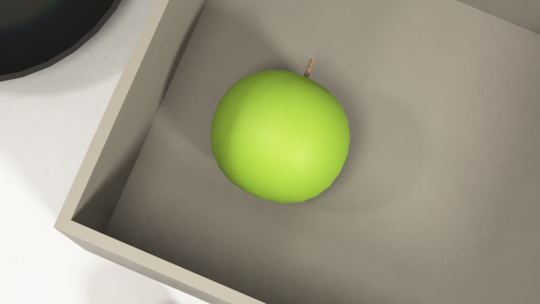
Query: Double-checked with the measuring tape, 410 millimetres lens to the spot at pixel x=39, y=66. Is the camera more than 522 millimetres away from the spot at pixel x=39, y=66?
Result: no
